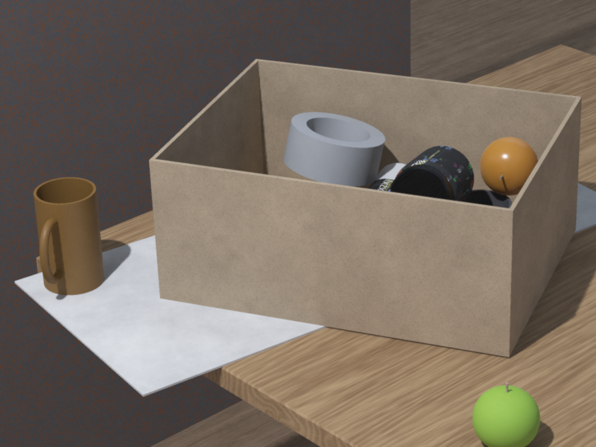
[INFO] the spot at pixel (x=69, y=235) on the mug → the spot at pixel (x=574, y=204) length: 0.6 m.
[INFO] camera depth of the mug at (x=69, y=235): 1.9 m.
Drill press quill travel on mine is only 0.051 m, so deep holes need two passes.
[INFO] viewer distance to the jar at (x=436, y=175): 1.8 m.
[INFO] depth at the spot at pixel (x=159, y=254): 1.9 m.
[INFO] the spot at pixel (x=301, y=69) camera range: 2.1 m.
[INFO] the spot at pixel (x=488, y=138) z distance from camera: 2 m.
